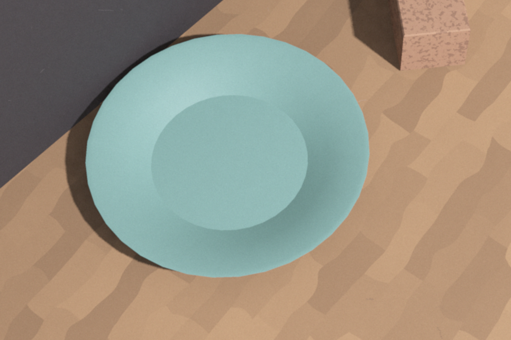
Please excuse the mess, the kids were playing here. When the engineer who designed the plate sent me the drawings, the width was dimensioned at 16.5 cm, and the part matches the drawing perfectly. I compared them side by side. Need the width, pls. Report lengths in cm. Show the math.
Physical size ≈ 16.5 cm (your figure)
Answer: 16.5 cm
